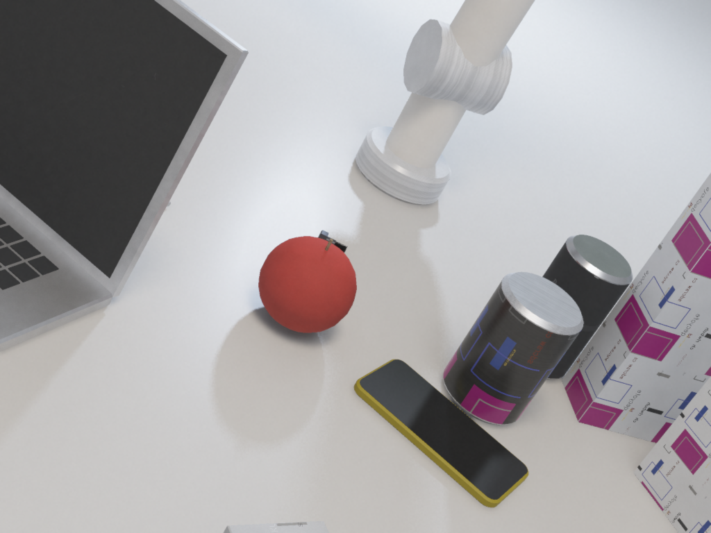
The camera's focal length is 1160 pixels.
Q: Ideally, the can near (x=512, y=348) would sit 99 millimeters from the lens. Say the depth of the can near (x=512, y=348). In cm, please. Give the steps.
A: Actual size: about 7.2 cm
Edges: (473, 323), (549, 374)
Size in pixels = sqrt((549 - 473)^2 + (374 - 323)^2) = 92 px
Distance from the camera = focal length * actual size / size in pixels = 1160 * 7.2 / 92 = 90.8 cm
